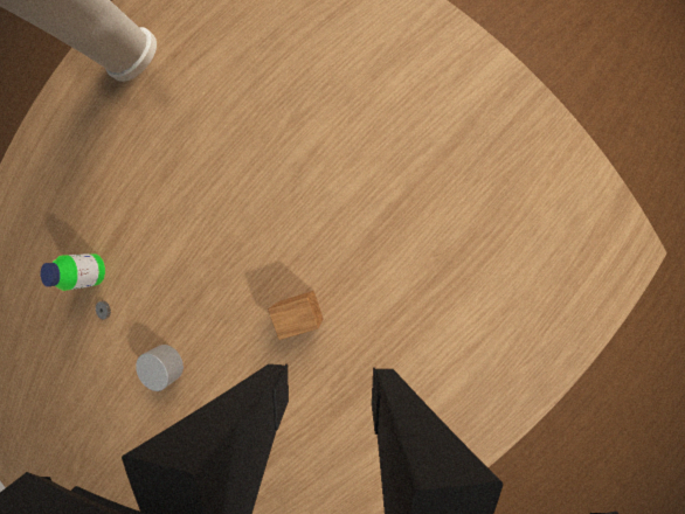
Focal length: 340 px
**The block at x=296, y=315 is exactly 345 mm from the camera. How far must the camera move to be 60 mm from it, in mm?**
It works out to 285 mm.

